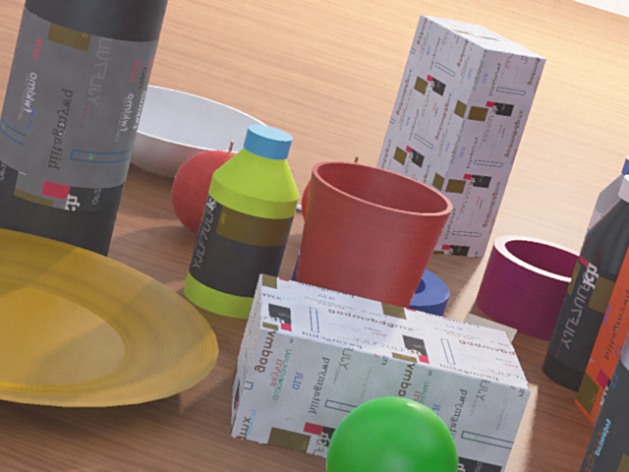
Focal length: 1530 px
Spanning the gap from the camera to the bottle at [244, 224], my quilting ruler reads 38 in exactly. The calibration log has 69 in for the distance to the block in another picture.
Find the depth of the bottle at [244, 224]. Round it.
38 in

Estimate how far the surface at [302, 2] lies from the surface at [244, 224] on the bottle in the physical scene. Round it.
About 51 in

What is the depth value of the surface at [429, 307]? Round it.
About 41 in

